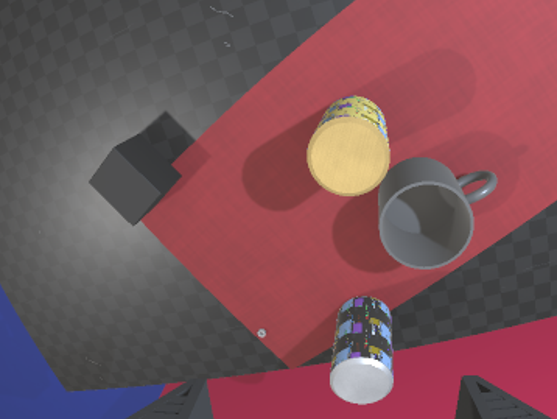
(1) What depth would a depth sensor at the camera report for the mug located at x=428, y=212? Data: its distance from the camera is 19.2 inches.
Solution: 19.2 inches
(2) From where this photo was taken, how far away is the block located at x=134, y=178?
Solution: About 18.7 inches
